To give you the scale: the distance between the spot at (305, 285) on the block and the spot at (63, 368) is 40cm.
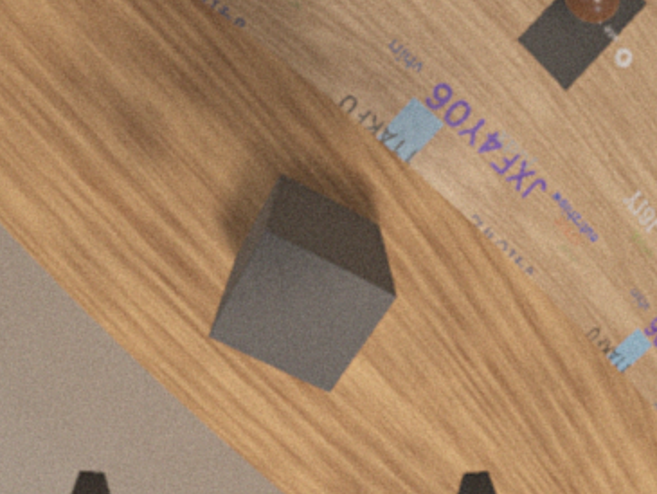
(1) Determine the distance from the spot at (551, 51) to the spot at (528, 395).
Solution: 20.1cm
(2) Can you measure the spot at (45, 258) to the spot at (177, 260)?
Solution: 7.8cm
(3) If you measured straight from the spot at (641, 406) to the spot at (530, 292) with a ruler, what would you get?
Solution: 13.1cm
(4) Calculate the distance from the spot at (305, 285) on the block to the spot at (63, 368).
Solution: 40cm
